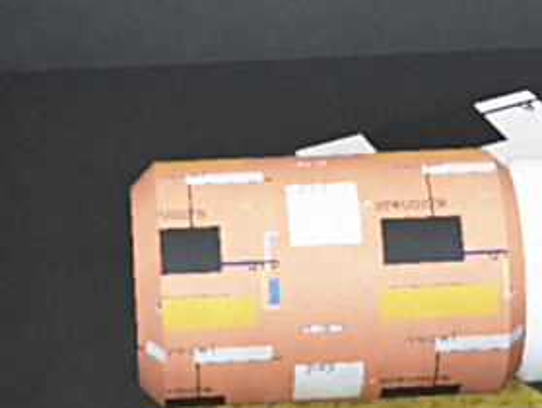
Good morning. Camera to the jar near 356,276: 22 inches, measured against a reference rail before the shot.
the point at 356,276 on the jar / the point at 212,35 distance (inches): 10.2
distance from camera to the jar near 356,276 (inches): 22
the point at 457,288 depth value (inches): 22.1
